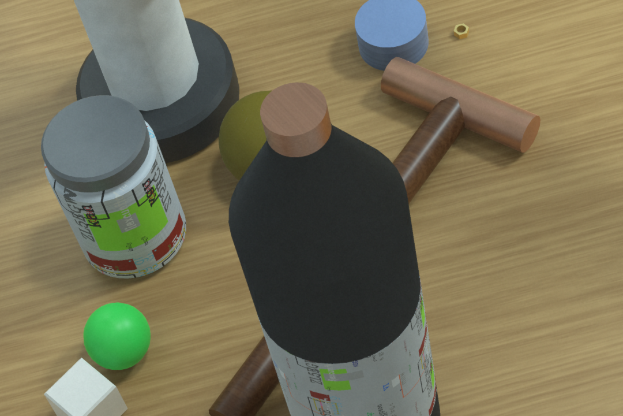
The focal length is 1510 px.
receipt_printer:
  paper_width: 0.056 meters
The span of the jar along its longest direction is 0.127 meters.
